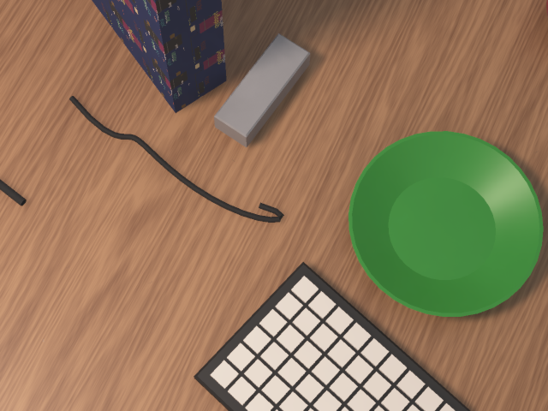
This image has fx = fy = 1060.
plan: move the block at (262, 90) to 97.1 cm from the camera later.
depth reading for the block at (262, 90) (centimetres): 90.8
